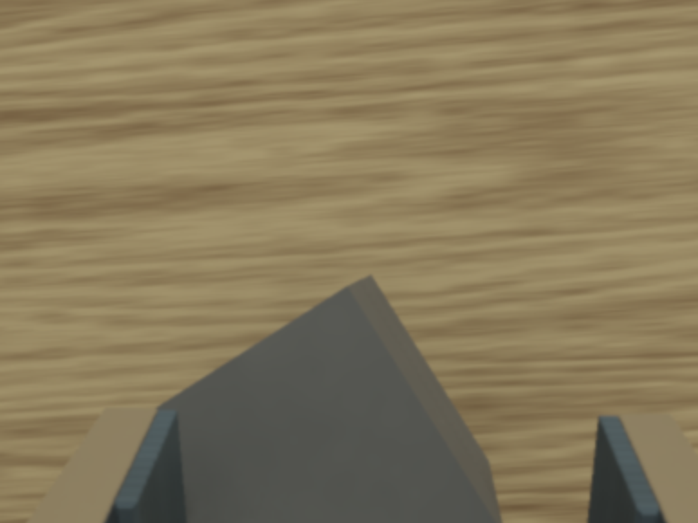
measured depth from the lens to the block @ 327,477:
11 cm
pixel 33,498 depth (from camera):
15 cm
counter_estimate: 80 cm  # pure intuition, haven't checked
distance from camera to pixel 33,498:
15 cm
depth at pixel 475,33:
14 cm
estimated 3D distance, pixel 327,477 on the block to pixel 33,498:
7 cm
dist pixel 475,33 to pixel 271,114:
4 cm
